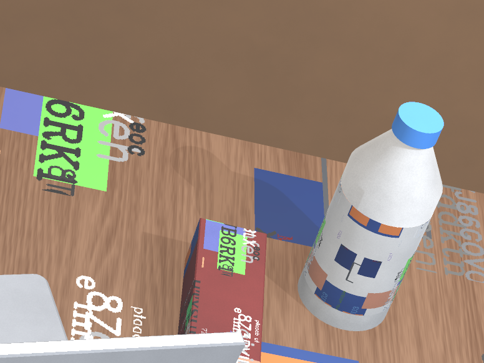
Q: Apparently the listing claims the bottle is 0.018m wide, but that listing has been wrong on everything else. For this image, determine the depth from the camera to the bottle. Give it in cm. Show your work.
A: Real size: about 6.2 cm
Edge pixels: (333, 196), (423, 234)
Size in pixels = sqrt((423 - 333)^2 + (234 - 196)^2) = 98 px
Focal length: about 1890 px
Depth = focal length * real size / size in pixels = 1890 * 6.2 / 98 = 119.6 cm
